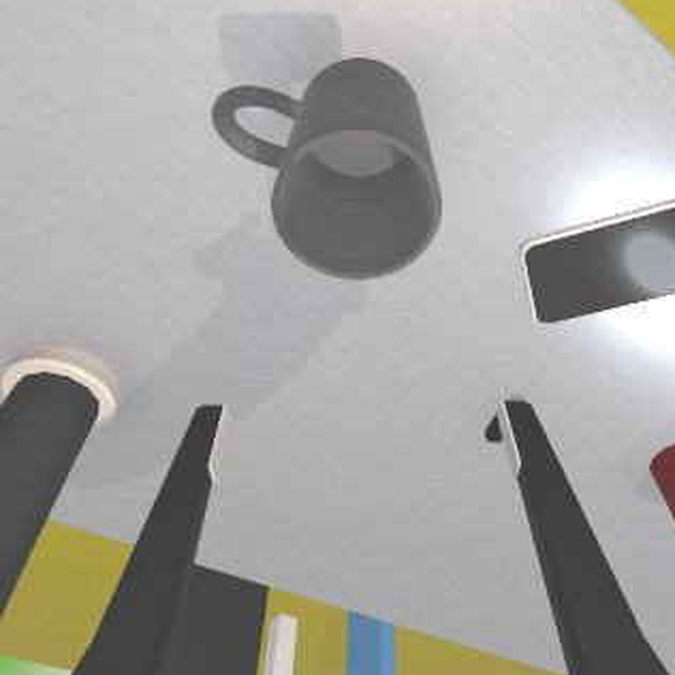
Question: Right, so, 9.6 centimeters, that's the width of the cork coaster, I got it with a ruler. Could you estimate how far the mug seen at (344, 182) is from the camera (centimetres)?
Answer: 29.6 centimeters

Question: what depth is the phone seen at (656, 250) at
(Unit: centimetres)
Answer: 32.6 centimeters

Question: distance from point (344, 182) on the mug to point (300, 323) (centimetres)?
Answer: 13.2 centimeters

